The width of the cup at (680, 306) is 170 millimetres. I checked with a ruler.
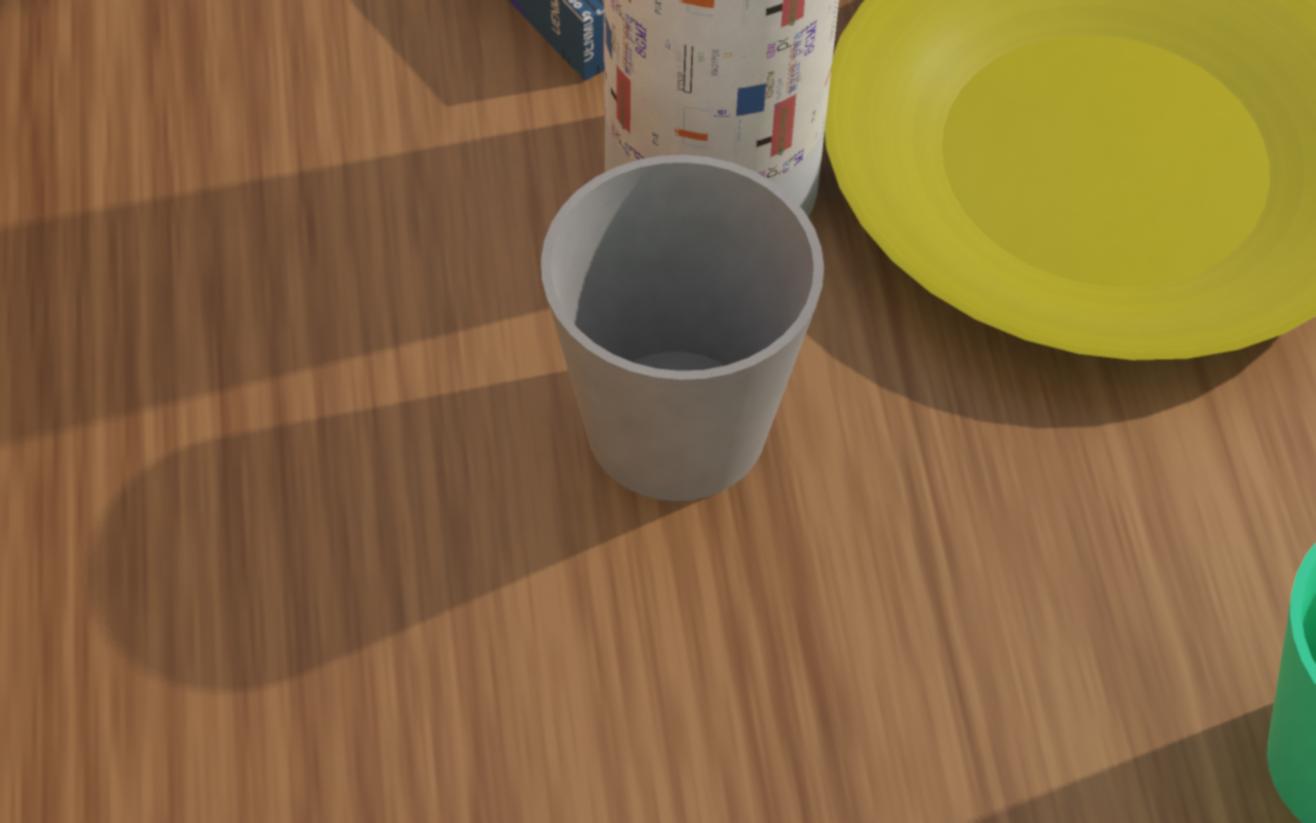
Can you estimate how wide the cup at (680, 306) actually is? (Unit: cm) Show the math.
Physical span ≈ 17.0 cm (from the question)
No estimate is needed, so the answer is 17.0 cm.
